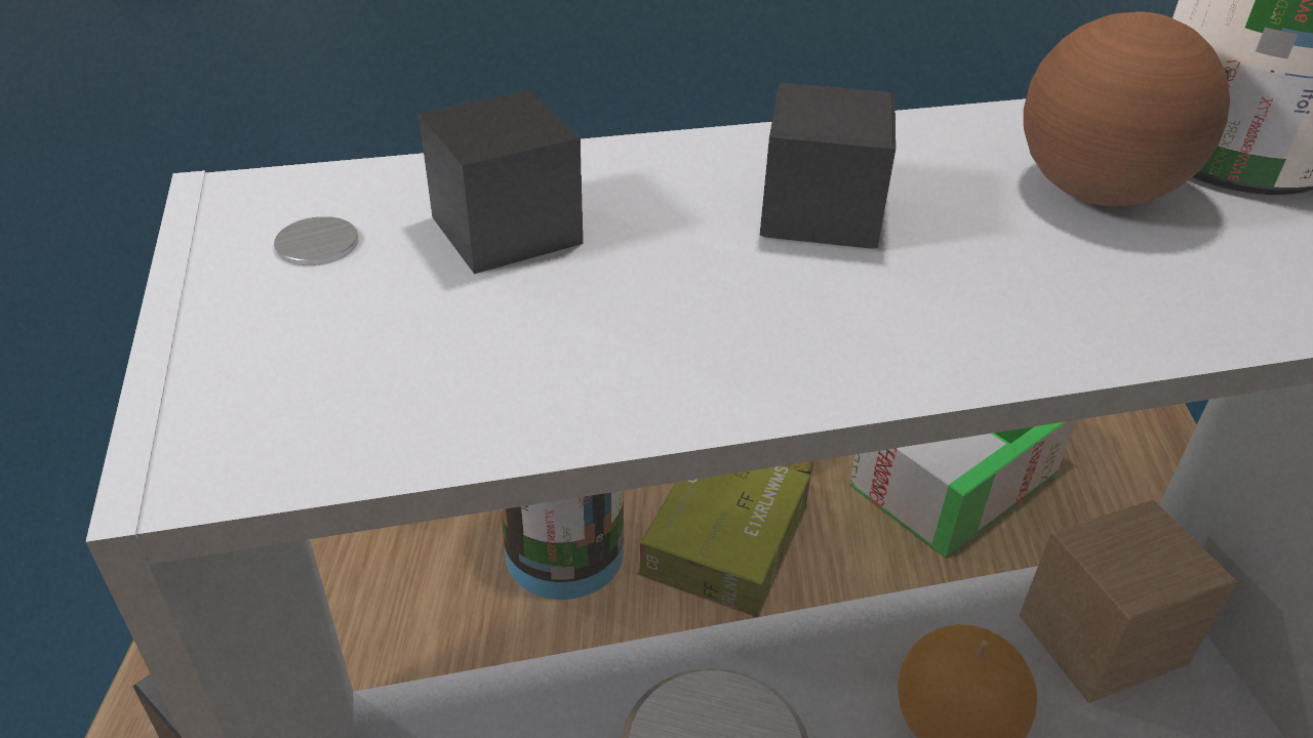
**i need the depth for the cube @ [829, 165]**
0.29 m

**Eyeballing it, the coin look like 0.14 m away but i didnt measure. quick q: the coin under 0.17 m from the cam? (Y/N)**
N

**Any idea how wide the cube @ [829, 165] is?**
0.03 m

